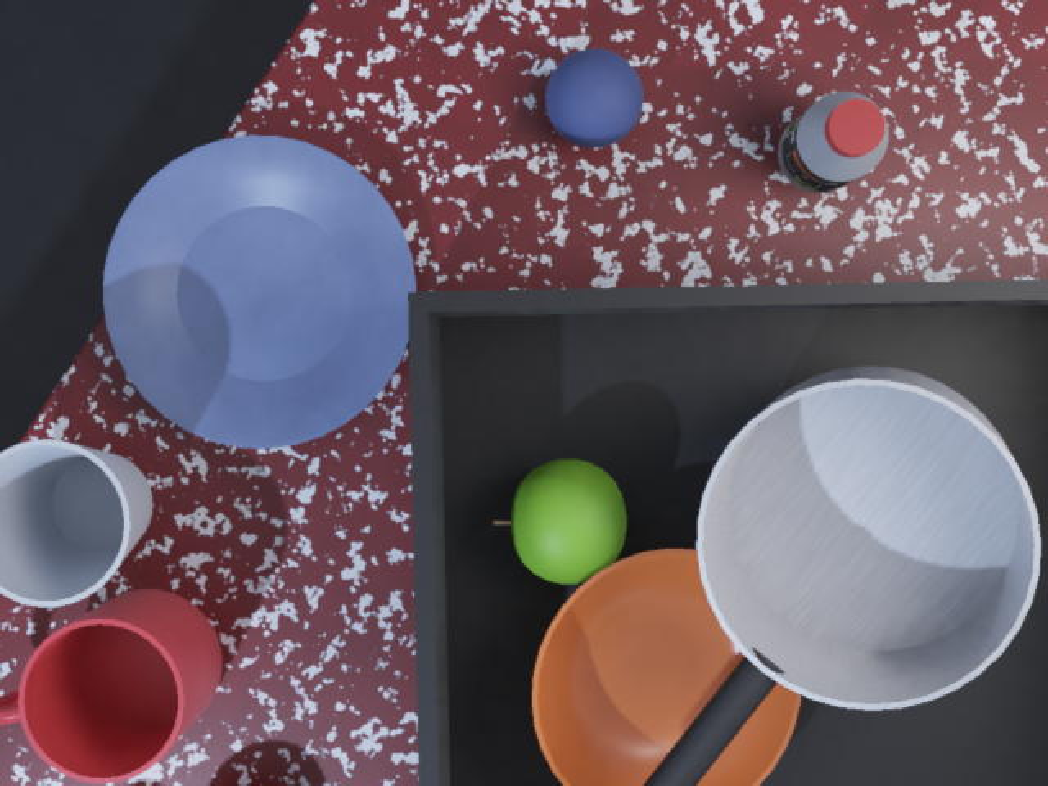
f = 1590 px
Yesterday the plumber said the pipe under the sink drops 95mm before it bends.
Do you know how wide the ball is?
55mm
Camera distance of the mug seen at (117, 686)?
959mm
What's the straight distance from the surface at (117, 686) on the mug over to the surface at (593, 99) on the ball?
451mm
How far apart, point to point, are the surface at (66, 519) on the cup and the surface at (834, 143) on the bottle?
501mm
